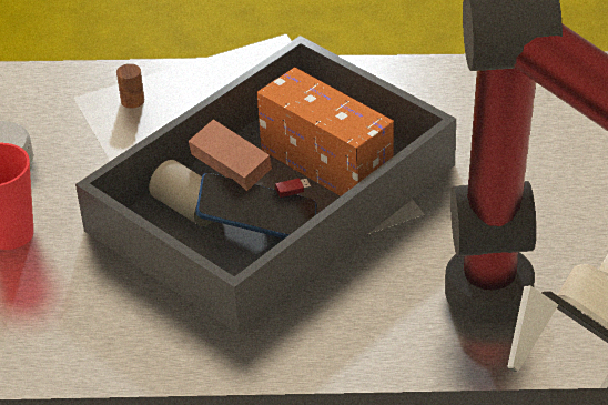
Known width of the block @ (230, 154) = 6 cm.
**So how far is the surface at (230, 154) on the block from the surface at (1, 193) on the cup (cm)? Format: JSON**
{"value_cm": 32}

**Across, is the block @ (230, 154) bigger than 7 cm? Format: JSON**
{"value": false}

